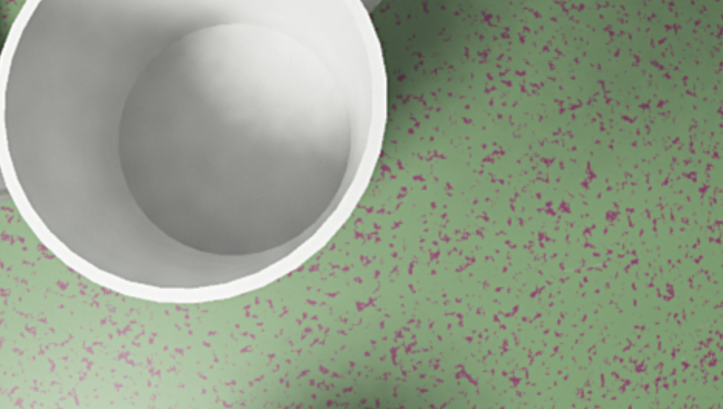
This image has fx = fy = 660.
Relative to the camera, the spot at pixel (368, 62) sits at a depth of 144 mm.
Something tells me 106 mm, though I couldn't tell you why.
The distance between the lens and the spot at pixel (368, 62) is 144 mm.
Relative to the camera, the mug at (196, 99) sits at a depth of 232 mm.
